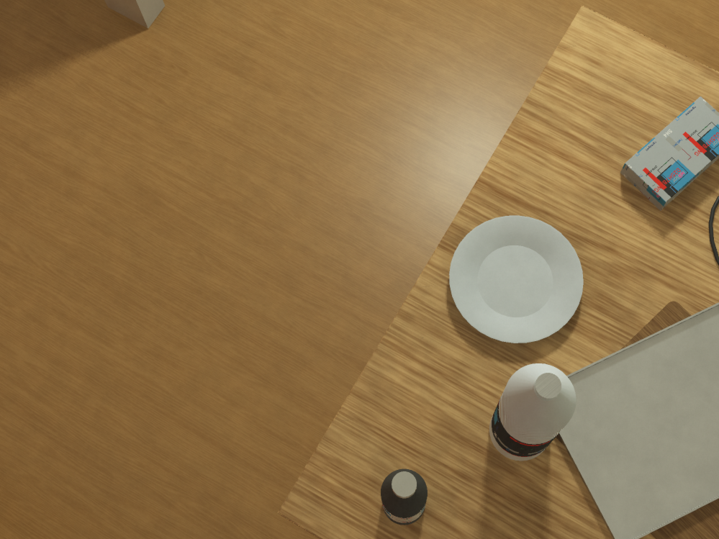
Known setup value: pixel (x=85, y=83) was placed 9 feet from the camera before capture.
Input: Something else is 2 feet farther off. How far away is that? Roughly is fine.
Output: 11 feet
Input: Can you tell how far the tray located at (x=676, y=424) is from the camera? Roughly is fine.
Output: 5 feet
